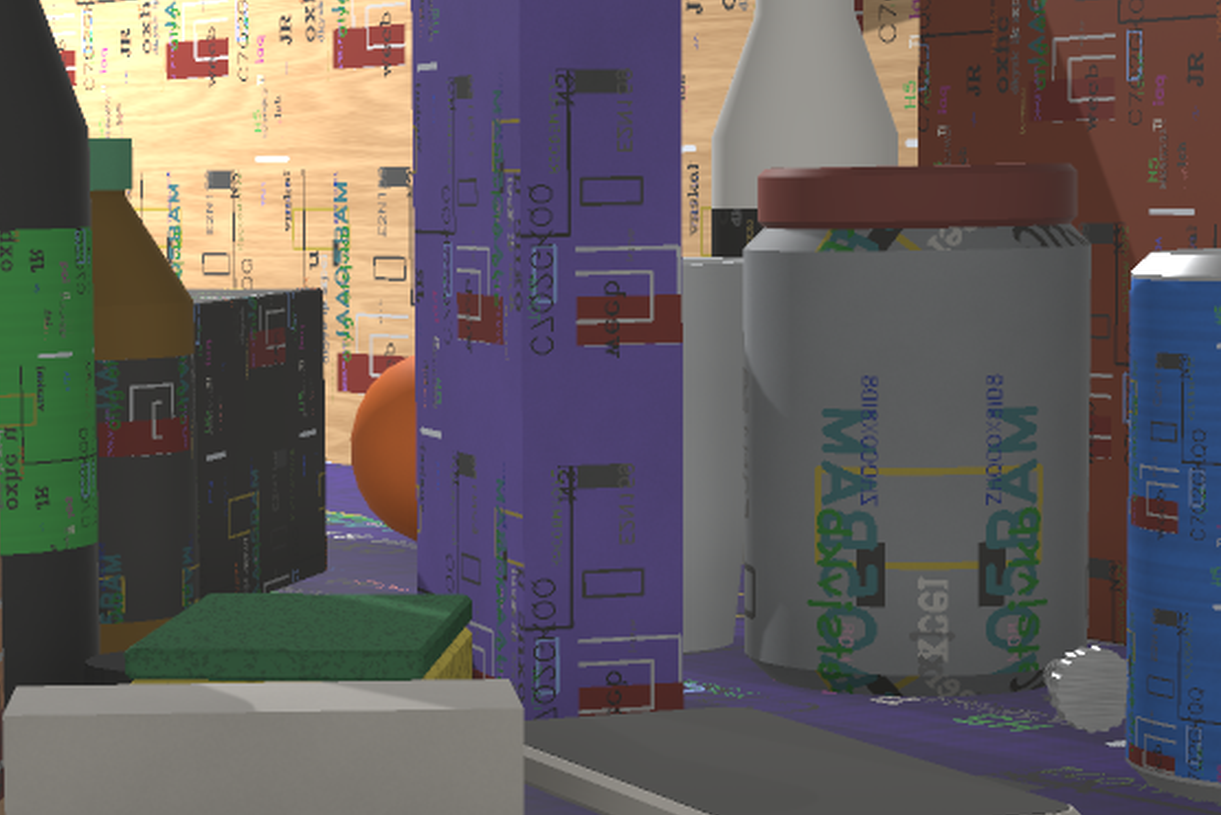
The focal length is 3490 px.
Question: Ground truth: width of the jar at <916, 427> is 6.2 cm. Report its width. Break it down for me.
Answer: Actual size ≈ 6.2 cm, as given
Answer: 6.2 cm
